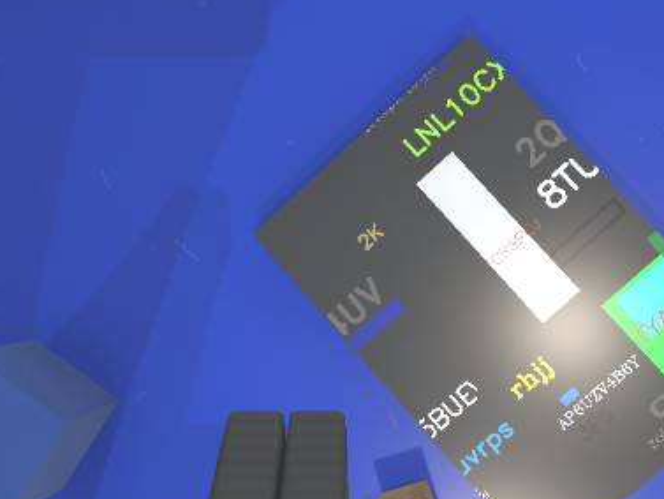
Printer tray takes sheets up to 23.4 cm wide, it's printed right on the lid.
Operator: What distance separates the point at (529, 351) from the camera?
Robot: Roughly 34.8 cm.
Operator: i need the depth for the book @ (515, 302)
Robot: Roughly 34.9 cm.
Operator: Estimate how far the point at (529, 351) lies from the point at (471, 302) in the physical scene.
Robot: Roughly 3.3 cm.
